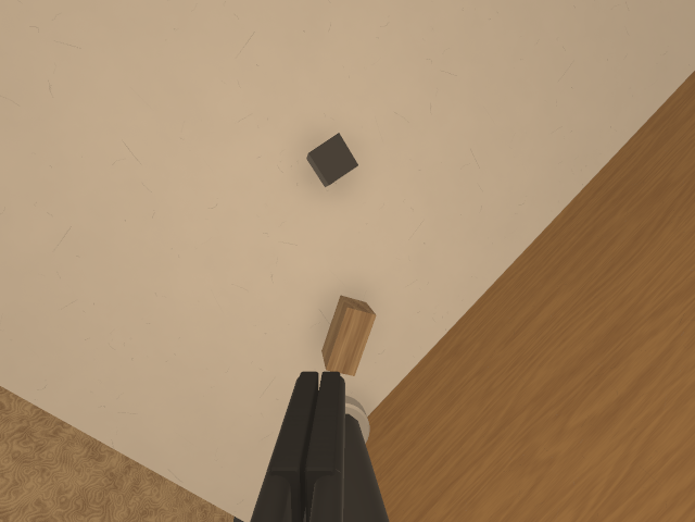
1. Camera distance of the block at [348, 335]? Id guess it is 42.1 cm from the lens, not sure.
33.9 cm.
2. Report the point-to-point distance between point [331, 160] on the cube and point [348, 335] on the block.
19 cm.
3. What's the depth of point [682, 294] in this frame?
45.9 cm.
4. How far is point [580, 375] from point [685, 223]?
33.6 cm.
